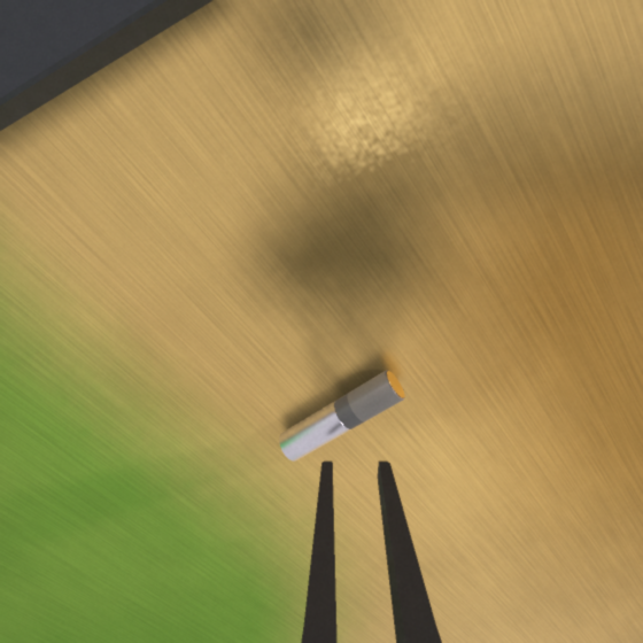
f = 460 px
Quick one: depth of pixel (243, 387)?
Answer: 15.2 centimetres
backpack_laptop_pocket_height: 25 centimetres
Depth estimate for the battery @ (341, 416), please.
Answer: 14.5 centimetres
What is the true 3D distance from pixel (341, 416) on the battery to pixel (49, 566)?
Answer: 16.1 centimetres
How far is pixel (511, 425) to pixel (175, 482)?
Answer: 12.5 centimetres
